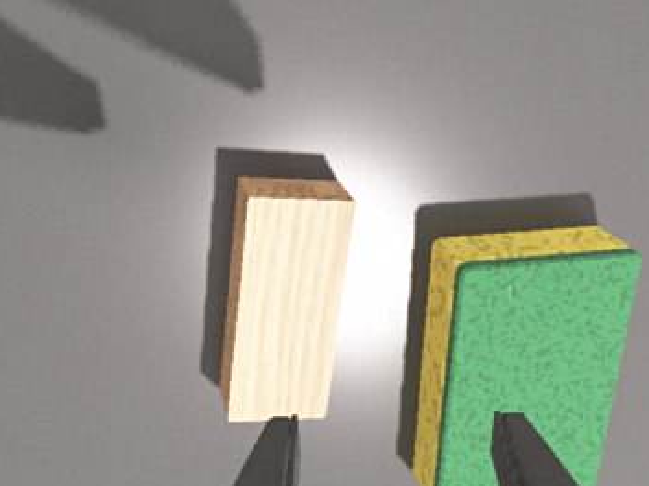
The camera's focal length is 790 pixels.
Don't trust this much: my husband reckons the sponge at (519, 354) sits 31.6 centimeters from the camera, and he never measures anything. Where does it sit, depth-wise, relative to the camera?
27 centimeters.

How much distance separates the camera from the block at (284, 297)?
About 24.7 centimeters from the camera.

